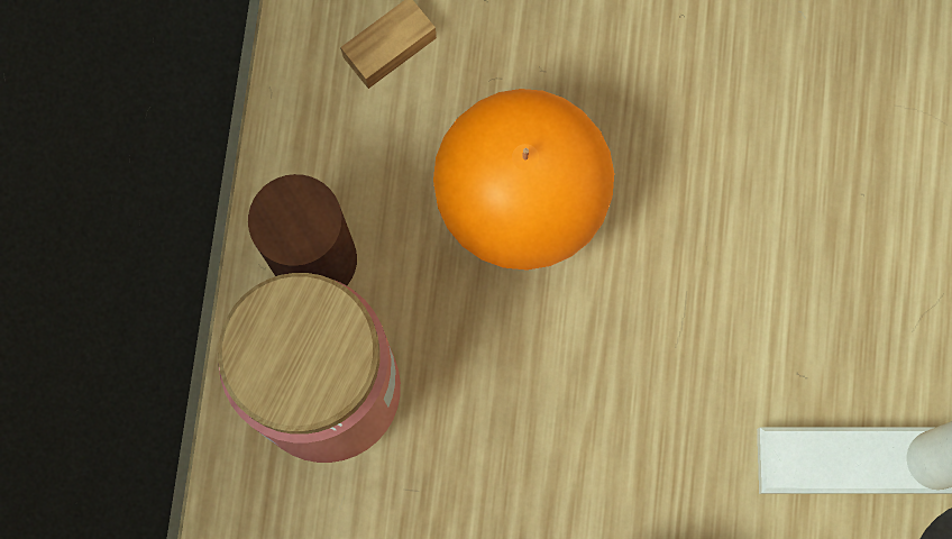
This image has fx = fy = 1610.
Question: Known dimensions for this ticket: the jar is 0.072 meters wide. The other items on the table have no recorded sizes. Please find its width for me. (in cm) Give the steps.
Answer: True size: about 7.2 cm (your figure)
No estimate is needed, so the answer is 7.2 cm.
